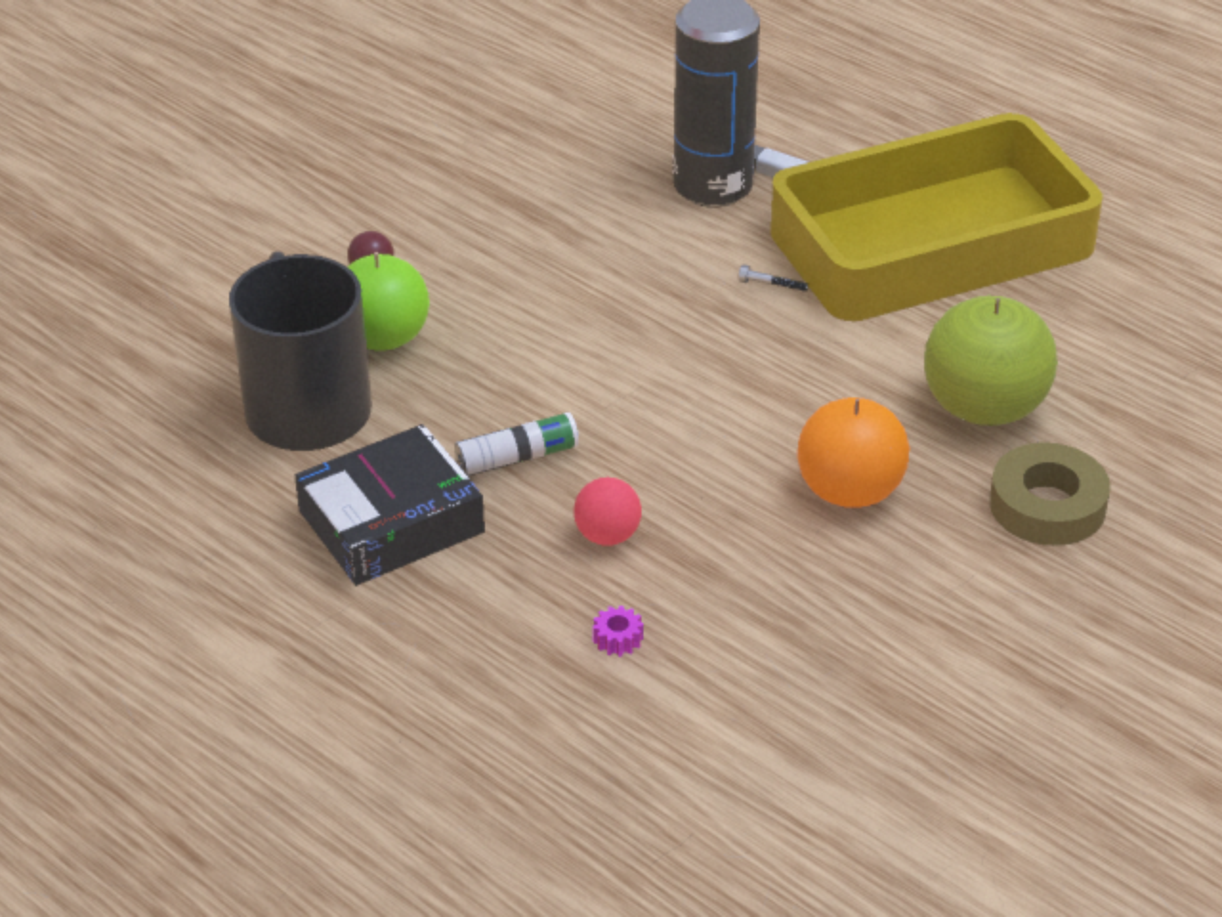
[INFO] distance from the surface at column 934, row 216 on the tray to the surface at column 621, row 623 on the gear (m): 0.42
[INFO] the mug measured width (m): 0.07
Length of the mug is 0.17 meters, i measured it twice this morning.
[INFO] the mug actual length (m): 0.17
